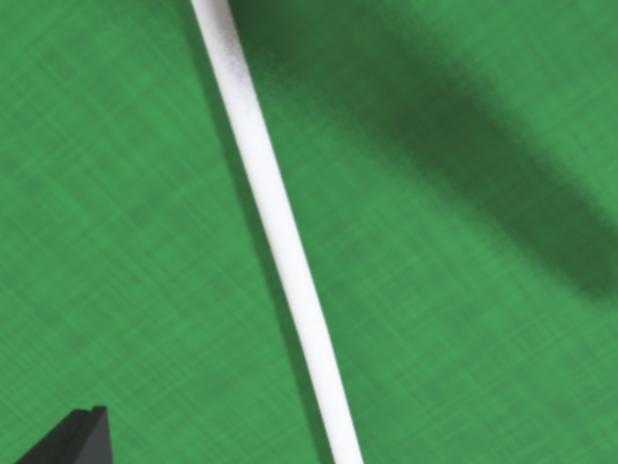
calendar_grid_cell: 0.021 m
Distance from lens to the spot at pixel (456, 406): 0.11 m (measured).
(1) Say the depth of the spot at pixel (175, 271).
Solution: about 0.106 m
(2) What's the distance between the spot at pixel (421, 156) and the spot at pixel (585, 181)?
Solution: about 0.02 m
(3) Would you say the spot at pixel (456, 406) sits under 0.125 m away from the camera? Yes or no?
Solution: yes
